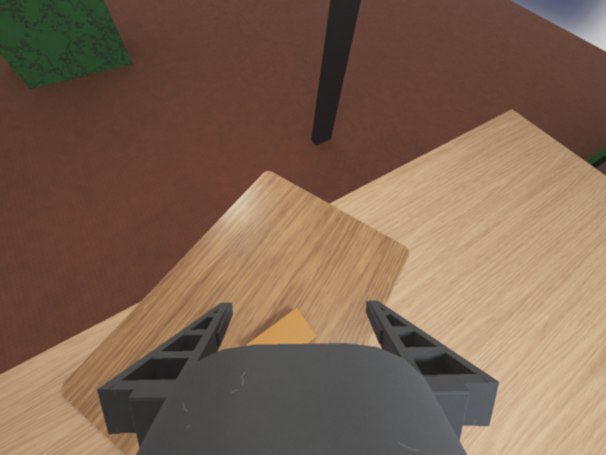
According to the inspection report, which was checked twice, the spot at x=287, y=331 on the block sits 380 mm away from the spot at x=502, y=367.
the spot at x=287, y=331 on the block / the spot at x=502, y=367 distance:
380 mm
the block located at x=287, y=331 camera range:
448 mm
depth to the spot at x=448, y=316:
513 mm
